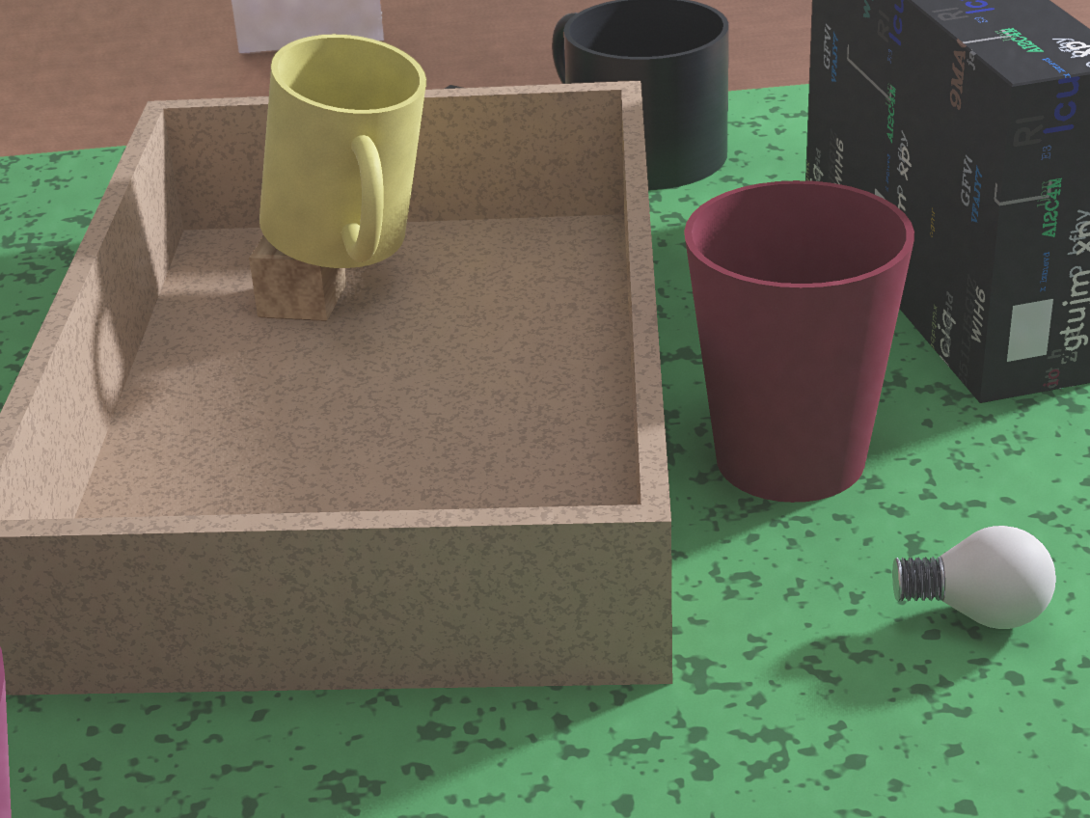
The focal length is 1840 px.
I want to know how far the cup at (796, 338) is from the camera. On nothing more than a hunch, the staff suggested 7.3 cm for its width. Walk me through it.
Real size ≈ 7.8 cm
Edge pixels: (696, 318), (888, 360)
Apparent size = √((888 − 696)² + (360 − 318)²) = 197 px
Depth = focal length × real size ÷ apparent size = 1840 × 7.8 ÷ 197 = 72.9 cm
